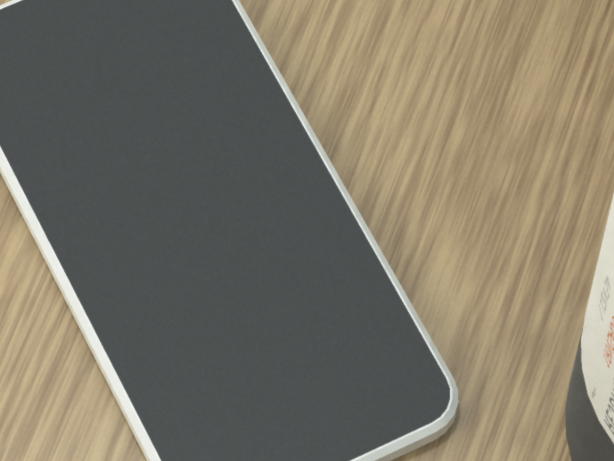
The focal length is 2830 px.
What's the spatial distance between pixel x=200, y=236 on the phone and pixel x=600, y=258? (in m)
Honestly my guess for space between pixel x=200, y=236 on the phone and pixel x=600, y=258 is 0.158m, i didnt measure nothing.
0.12
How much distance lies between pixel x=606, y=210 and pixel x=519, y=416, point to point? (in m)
0.06
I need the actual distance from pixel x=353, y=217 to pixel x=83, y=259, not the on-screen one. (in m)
0.066
